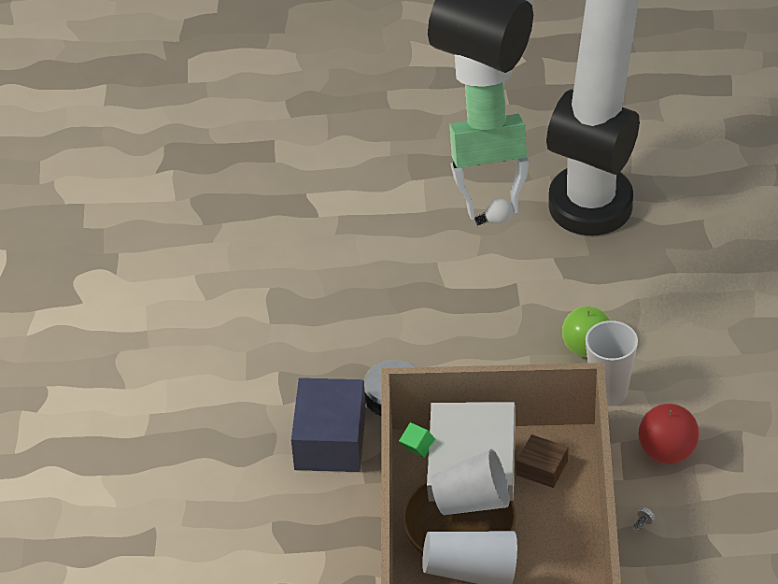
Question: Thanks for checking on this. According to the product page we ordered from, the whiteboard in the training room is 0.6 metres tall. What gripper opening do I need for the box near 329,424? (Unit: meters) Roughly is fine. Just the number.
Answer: 0.1

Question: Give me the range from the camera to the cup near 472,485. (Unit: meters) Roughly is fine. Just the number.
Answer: 3.2

